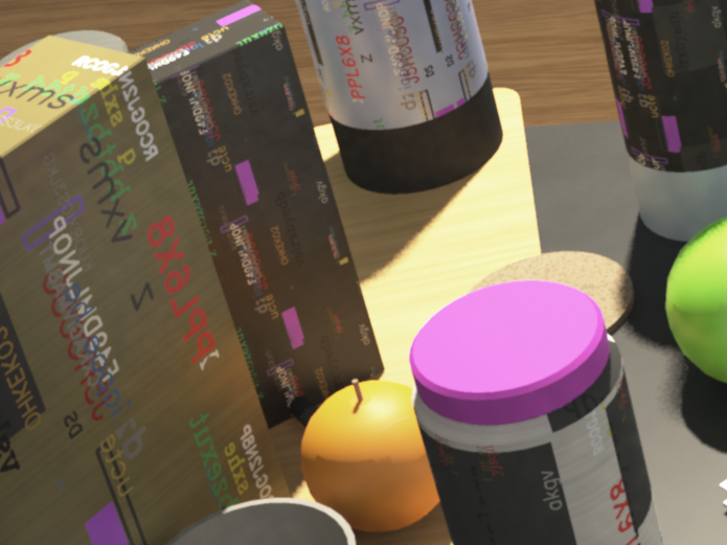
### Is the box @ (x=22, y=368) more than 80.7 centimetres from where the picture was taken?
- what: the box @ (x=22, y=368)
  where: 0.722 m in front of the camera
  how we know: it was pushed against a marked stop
No.

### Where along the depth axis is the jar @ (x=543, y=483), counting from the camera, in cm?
About 66.7 centimetres.

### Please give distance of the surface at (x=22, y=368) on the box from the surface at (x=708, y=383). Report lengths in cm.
About 23.7 centimetres.

